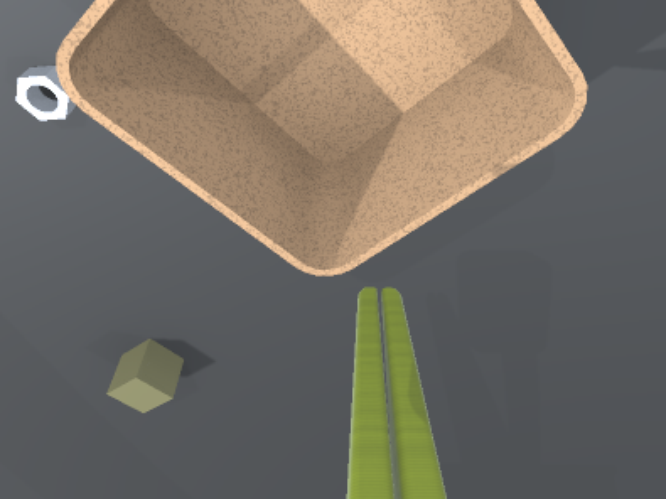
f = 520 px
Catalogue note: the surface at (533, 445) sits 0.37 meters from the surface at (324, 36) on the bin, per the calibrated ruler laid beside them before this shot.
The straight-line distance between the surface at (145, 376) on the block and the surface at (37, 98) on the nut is 0.18 meters.
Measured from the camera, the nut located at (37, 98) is 0.22 meters away.
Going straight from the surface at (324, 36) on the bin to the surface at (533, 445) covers 0.37 meters.
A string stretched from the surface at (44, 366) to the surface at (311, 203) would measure 0.25 meters.
